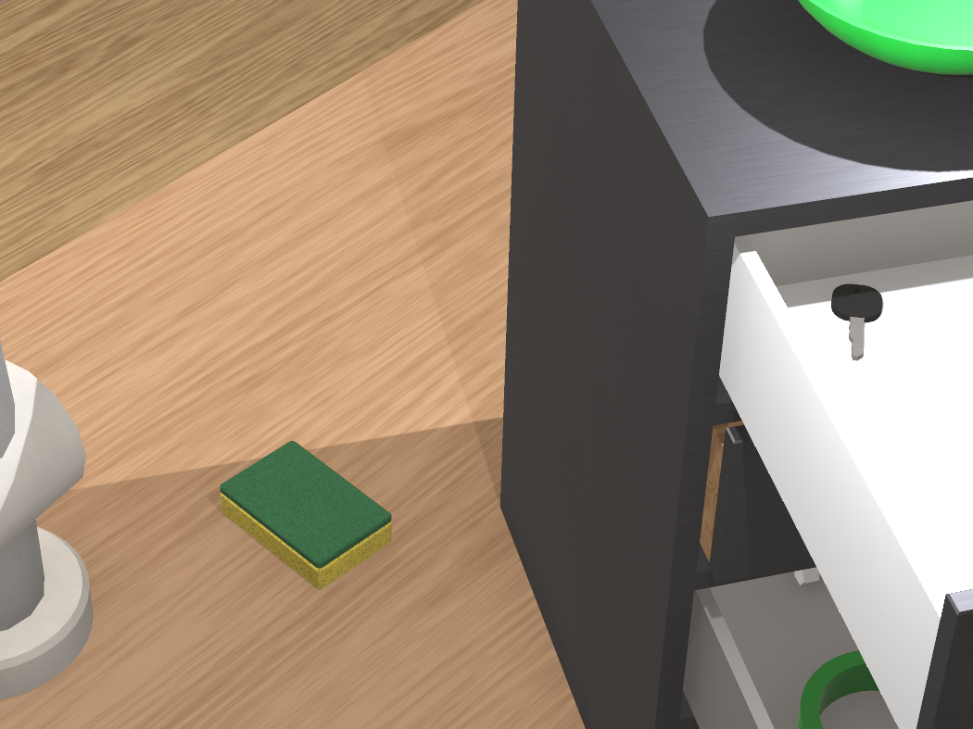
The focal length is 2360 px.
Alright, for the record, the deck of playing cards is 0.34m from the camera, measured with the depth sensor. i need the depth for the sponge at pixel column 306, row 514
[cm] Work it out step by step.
Real size ≈ 7.2 cm
Endpoints: (273, 553), (337, 474)
Size in the image = √((337 − 273)² + (553 − 474)²) = 102 px
Depth = focal length × real size / size in the image = 2360 × 7.2 / 102 = 166.6 cm
